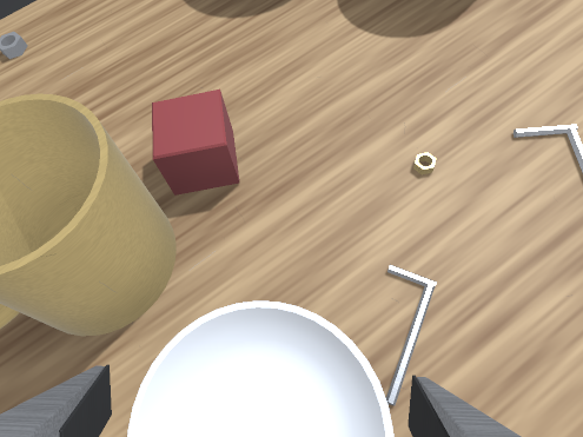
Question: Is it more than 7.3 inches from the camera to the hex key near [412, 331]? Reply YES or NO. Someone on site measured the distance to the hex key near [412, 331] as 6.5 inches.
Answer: NO.

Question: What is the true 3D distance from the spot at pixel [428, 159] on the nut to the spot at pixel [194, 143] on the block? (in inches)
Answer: 3.9 inches.

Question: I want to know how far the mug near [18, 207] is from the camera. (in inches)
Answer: 7 inches.

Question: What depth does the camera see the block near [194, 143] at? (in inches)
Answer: 7 inches.

